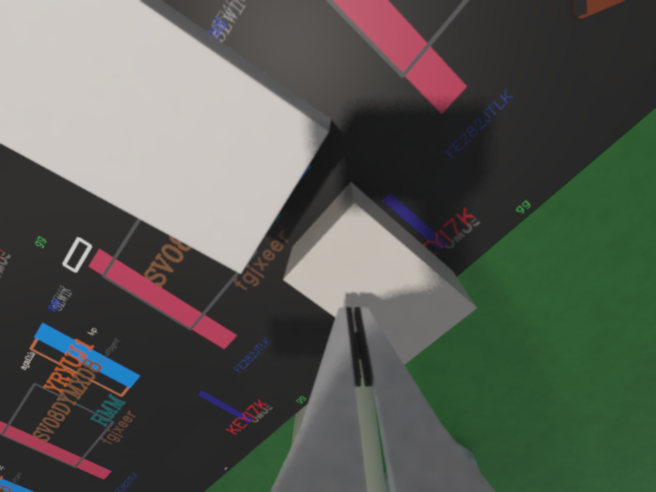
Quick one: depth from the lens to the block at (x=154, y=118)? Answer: Depth: 3.5 inches.
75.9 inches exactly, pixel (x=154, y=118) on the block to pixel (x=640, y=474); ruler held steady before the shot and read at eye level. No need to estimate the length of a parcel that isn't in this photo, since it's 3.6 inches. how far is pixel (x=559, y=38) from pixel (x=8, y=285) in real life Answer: 11.1 inches
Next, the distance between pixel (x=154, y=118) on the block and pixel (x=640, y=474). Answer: It's 75.9 inches.
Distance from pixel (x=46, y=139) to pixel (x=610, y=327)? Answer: I get 51.2 inches.
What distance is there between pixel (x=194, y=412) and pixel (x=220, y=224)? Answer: It comes to 6.7 inches.
